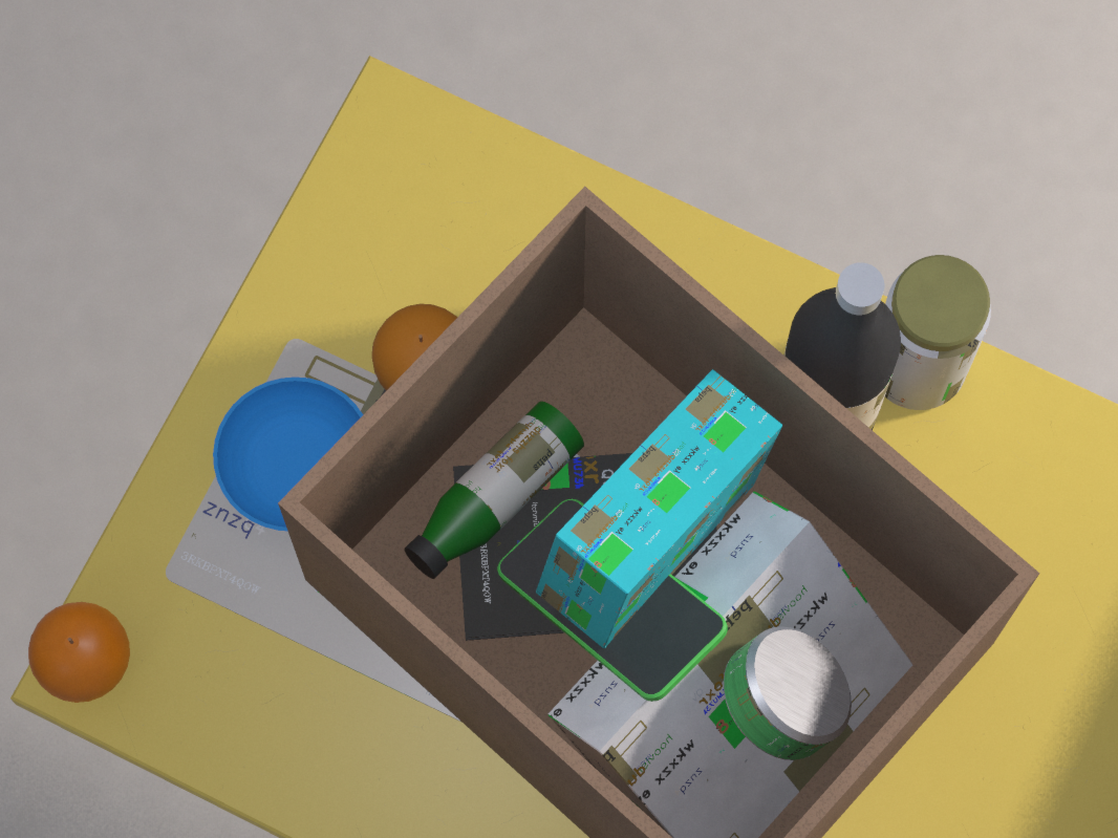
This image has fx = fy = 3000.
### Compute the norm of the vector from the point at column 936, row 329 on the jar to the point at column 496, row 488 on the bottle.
0.32 meters.

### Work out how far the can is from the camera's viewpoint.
1.97 meters.

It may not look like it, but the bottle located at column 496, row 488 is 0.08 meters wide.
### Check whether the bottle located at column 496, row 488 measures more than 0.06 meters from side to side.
Yes.

